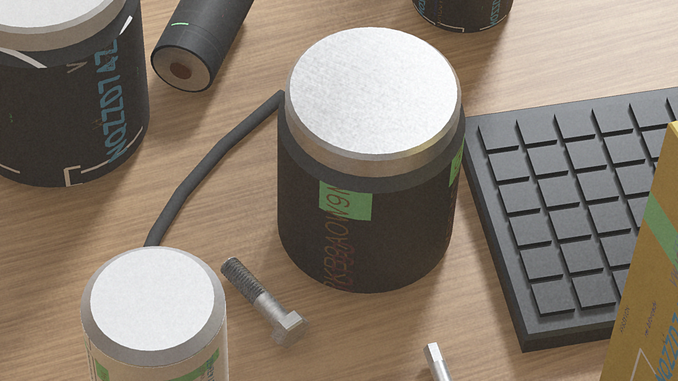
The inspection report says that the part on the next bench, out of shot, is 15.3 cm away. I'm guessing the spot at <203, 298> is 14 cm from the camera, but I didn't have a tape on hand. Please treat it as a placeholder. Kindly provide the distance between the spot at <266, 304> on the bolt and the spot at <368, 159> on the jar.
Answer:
The 3D distance between the spot at <266, 304> on the bolt and the spot at <368, 159> on the jar comes to 9.7 cm.
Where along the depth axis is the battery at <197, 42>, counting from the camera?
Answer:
The distance from the camera to the battery at <197, 42> is 87.3 cm.
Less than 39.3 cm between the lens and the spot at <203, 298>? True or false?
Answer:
False.
